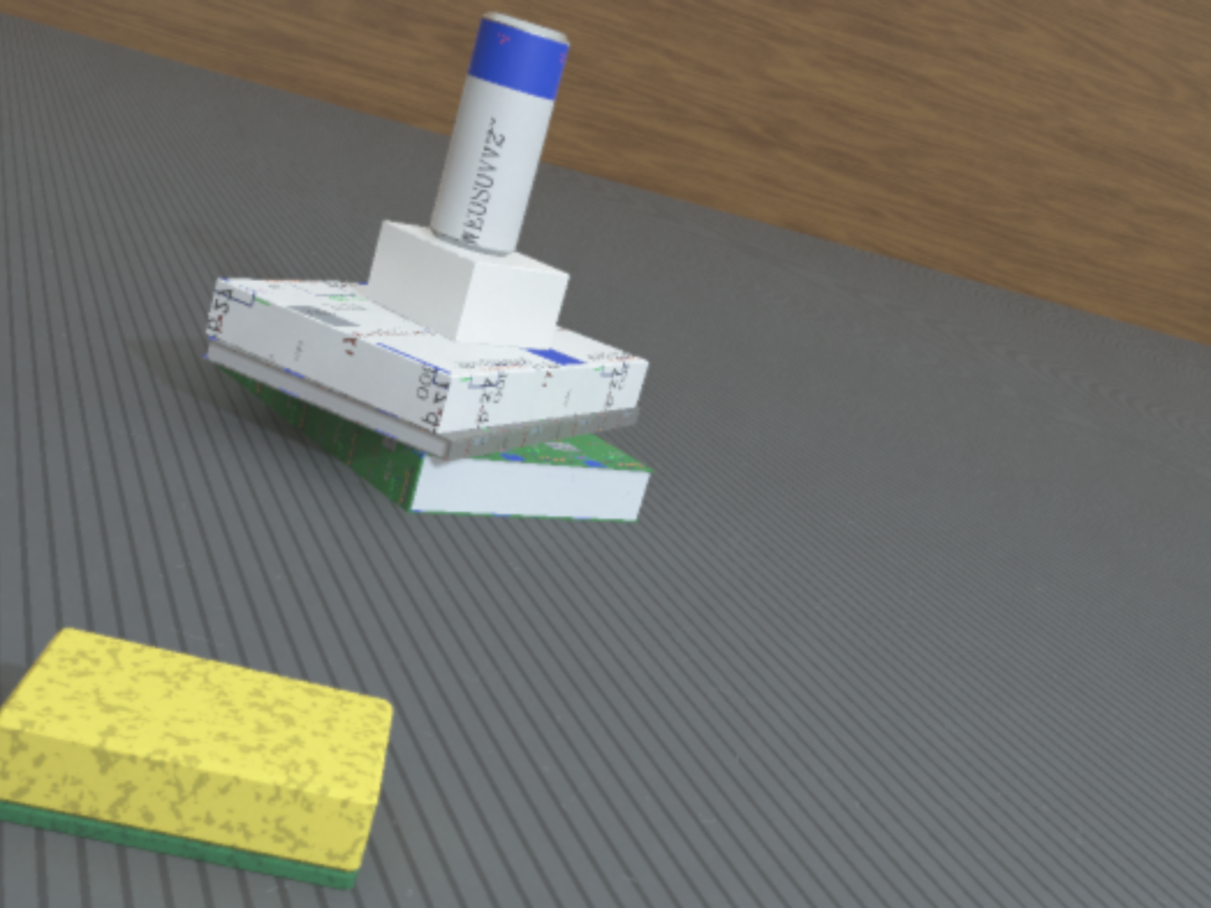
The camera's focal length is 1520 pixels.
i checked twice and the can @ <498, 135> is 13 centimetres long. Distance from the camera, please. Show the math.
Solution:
True size ≈ 13.0 cm, as given
Endpoints: (467, 249), (527, 23)
Size in pixels = √((527 − 467)² + (249 − 23)²) = 234 px
Distance from the camera = focal length × true size / size in pixels = 1520 × 13.0 / 234 = 84.4 cm
